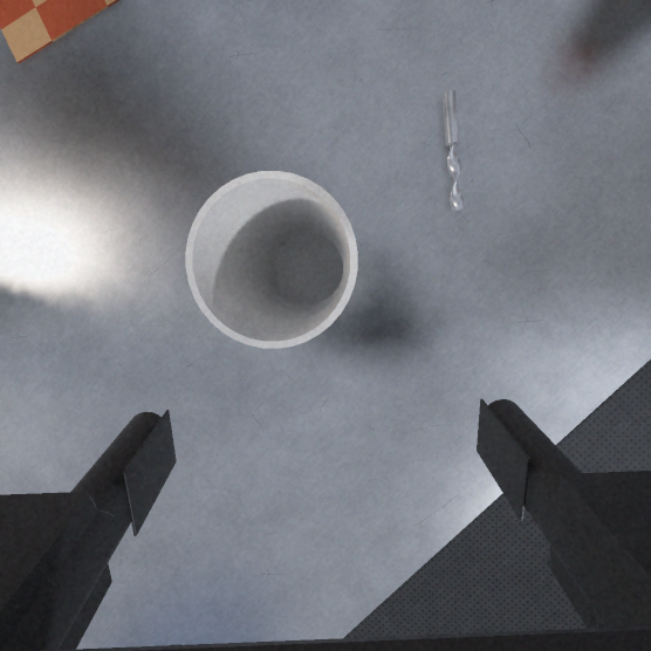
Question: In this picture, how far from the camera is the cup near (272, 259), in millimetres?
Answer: About 274 millimetres.

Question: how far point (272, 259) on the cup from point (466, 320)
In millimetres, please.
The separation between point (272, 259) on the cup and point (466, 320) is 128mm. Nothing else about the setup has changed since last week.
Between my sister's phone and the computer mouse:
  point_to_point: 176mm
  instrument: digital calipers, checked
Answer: 128 millimetres.

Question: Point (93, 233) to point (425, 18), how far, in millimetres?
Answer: About 251 millimetres.

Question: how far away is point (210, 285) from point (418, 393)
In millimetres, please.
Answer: About 155 millimetres.

